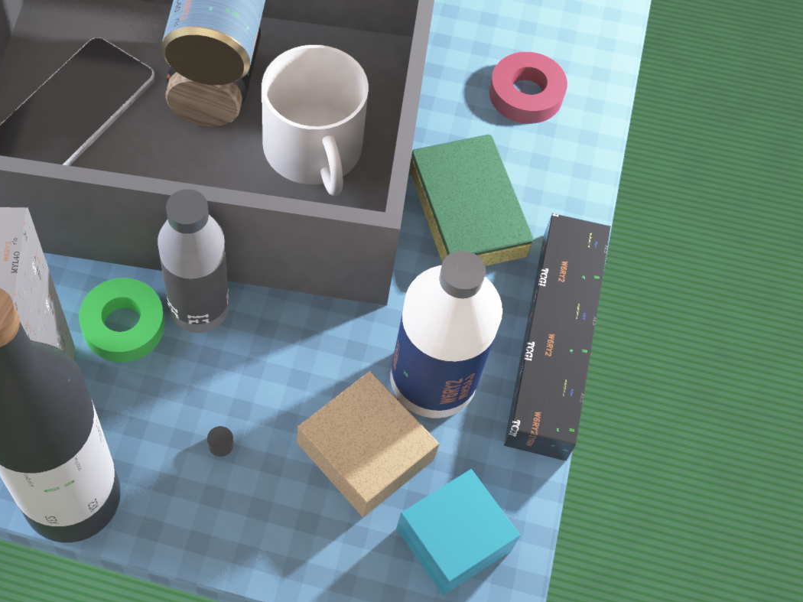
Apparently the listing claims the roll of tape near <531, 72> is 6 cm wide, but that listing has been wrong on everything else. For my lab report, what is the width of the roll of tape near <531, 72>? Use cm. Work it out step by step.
Distance from the camera ≈ 106.8 cm
Edge pixels: (492, 78), (564, 96)
Apparent span = √((564 - 492)² + (96 - 78)²) = 74 px
Focal length ≈ 1190 px
Real span = distance from the camera × apparent span / focal length = 106.8 × 74 / 1190 = 6.6 cm
